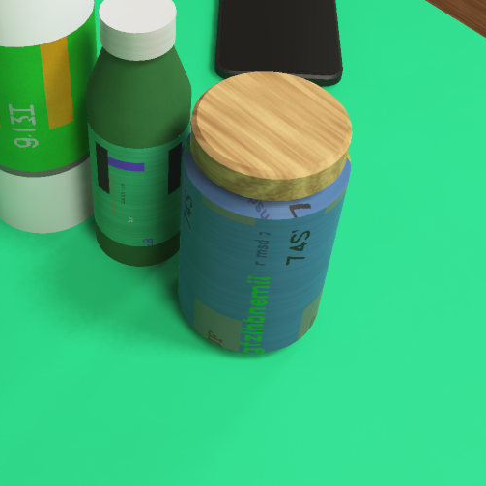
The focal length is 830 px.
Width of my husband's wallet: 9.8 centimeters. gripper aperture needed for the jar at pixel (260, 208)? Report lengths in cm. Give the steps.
Depth ≈ 31.5 cm
Endpoints: (181, 193), (337, 230)
Span in pixels = √((337 − 181)² + (230 − 193)²) = 160 px
Actual span = depth × span in pixels / focal length = 31.5 × 160 / 830 = 6.1 cm
